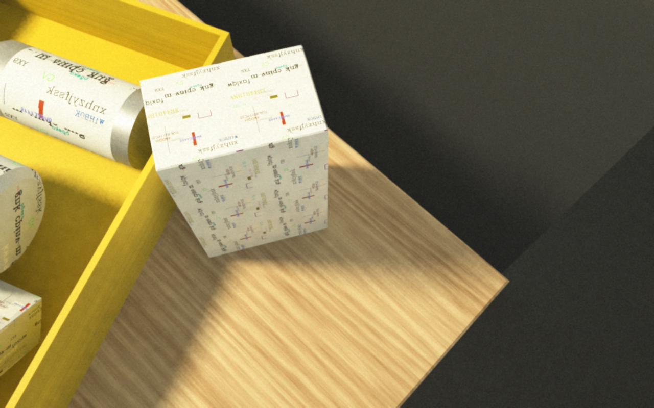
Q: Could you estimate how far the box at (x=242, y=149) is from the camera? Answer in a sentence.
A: Relative to the camera, the box at (x=242, y=149) sits at a depth of 333 millimetres.
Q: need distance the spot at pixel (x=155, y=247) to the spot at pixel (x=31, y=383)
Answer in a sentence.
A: The spot at pixel (x=155, y=247) and the spot at pixel (x=31, y=383) are 140 millimetres apart.
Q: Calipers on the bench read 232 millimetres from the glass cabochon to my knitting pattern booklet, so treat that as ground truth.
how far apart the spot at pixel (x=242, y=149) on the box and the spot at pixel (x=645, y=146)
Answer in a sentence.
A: In the real scene, the spot at pixel (x=242, y=149) on the box and the spot at pixel (x=645, y=146) are separated by 1228 millimetres, point to point.
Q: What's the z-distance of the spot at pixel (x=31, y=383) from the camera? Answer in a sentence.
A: The distance from the camera to the spot at pixel (x=31, y=383) is 376 millimetres.
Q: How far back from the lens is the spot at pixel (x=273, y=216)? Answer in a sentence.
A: The depth at the spot at pixel (x=273, y=216) is 435 millimetres.
